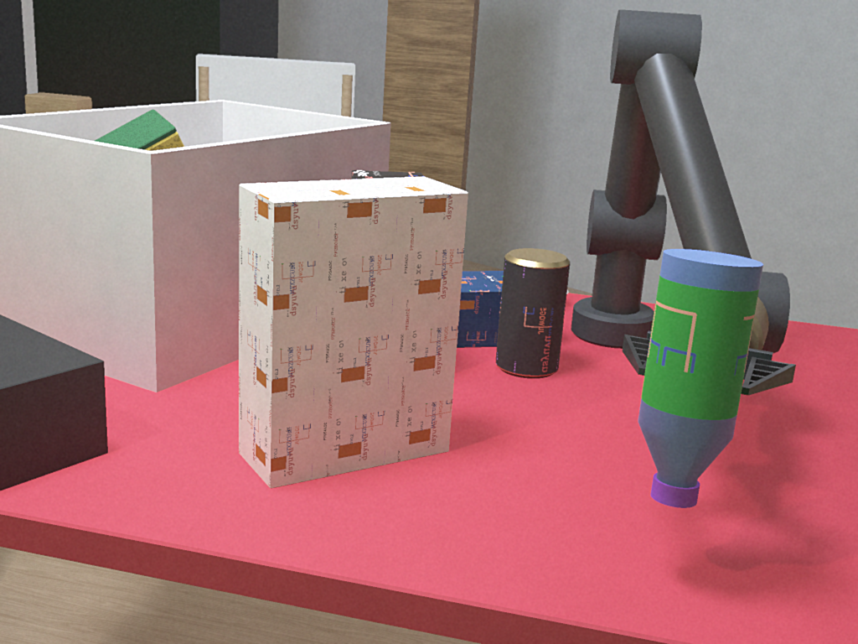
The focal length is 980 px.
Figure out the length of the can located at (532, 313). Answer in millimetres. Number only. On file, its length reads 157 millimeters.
157

